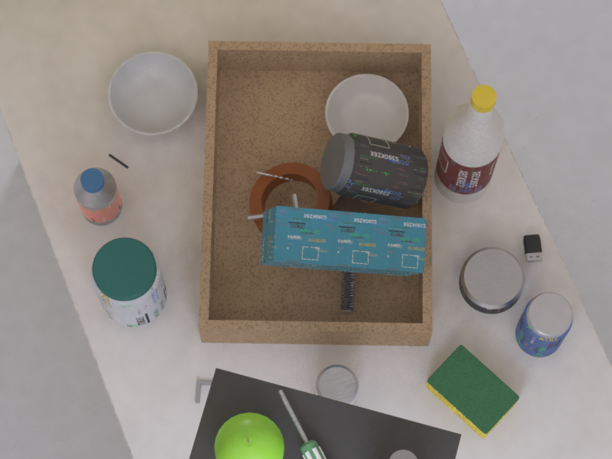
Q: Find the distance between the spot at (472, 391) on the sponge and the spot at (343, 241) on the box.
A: 0.3 m
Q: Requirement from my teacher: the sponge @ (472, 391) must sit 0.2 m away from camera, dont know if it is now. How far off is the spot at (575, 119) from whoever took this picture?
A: 3.1 m
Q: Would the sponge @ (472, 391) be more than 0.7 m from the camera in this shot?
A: yes
